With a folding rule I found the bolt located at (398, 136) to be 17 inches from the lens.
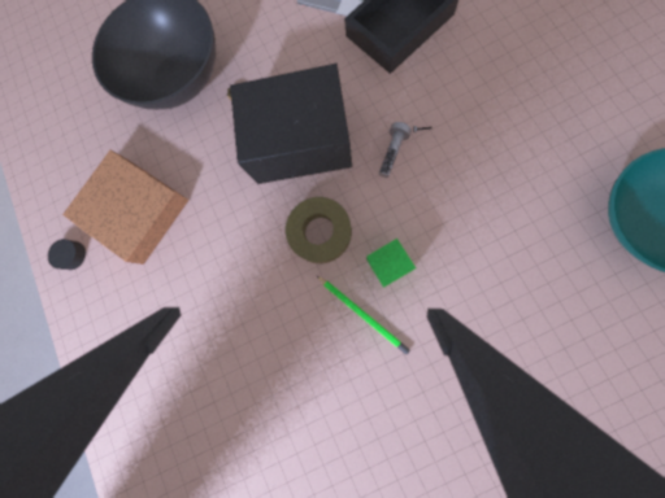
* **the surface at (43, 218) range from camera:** 20 inches
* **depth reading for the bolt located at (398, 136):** 17 inches
